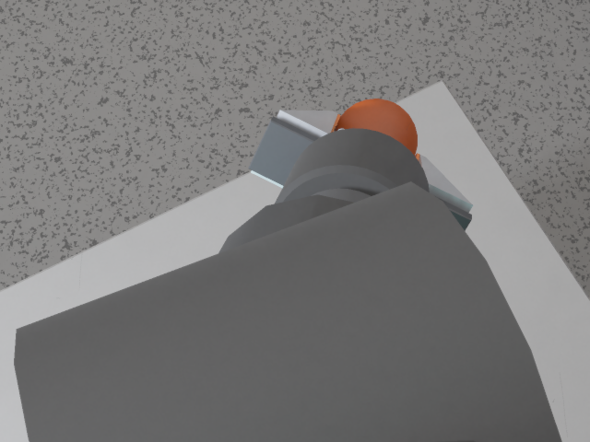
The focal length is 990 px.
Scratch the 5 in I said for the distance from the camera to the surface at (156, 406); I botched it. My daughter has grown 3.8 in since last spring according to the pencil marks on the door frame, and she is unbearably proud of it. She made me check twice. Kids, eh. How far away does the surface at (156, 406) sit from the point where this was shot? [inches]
In camera coordinates, the surface at (156, 406) has a depth of 8 in.
